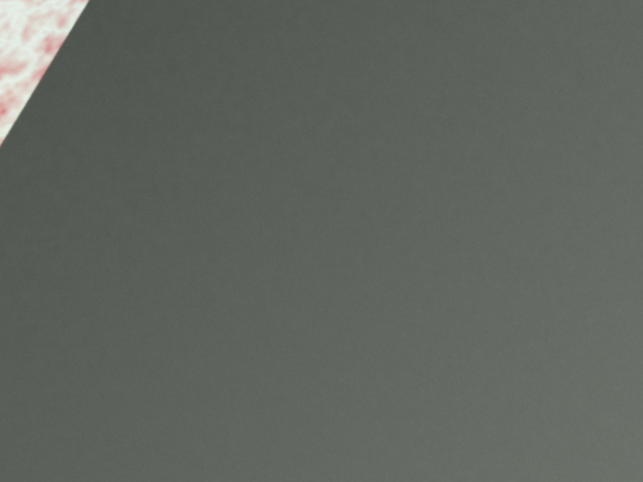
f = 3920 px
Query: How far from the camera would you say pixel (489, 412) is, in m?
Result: 0.645 metres
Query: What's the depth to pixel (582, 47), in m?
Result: 0.684 metres
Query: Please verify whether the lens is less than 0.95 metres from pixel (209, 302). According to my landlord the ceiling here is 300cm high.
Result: yep
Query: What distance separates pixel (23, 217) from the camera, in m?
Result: 0.698 metres
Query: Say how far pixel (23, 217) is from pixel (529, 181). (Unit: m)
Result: 0.093 metres
